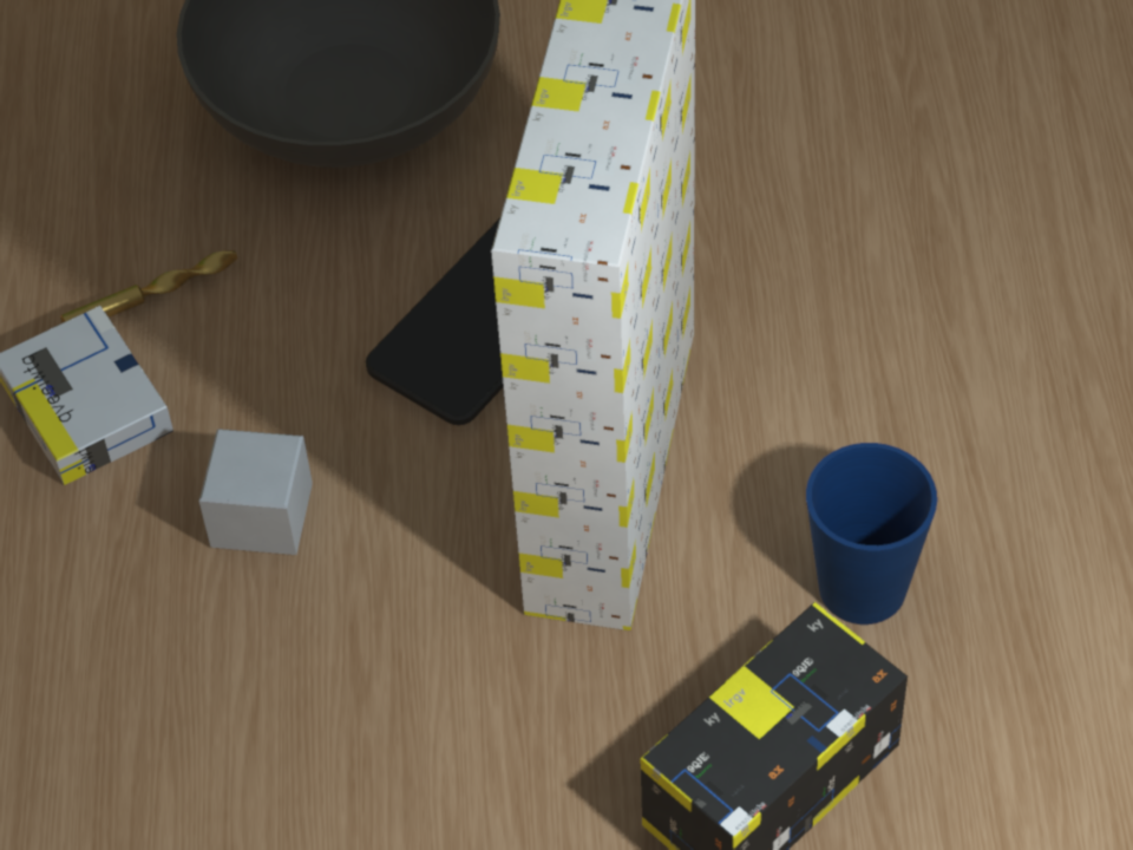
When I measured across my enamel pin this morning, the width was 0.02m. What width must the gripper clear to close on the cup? 0.06m
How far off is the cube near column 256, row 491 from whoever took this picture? 1.5m
